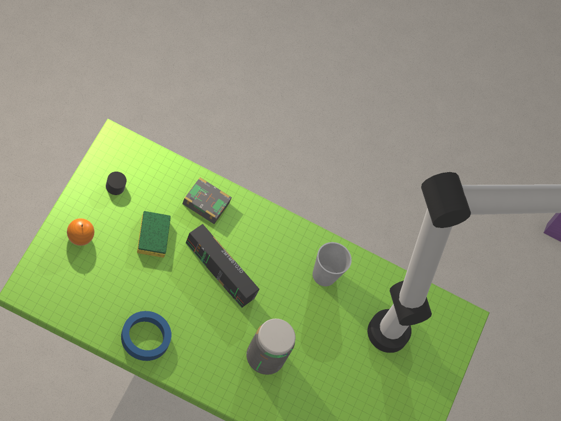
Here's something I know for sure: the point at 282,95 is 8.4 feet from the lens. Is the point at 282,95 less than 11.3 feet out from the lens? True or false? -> True
